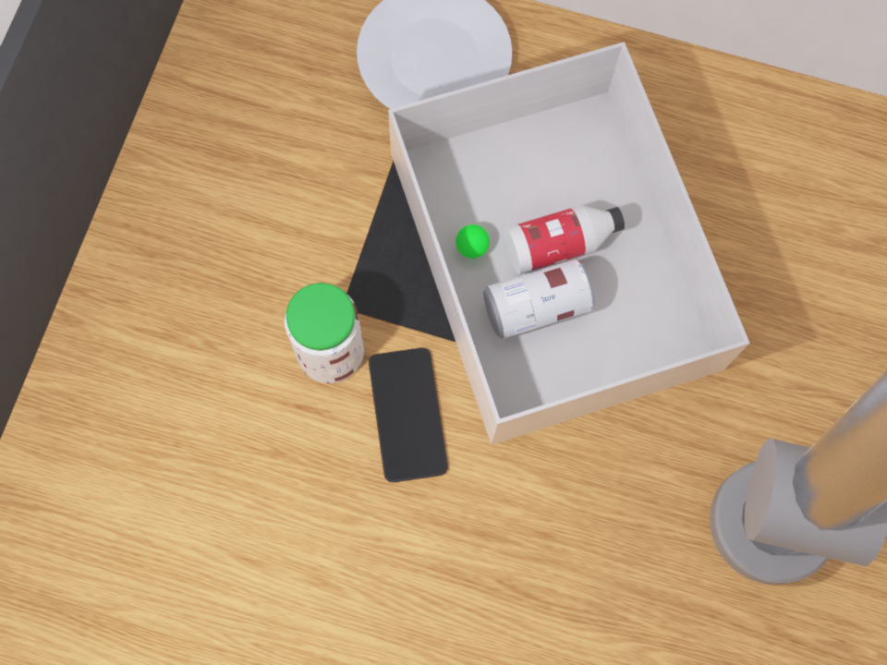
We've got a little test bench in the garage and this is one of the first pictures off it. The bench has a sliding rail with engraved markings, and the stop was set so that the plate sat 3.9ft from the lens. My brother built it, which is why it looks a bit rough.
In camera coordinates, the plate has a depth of 3.9ft.
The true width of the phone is 0.2ft.
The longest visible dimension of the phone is 0.4ft.
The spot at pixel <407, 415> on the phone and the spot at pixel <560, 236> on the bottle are 0.7ft apart.
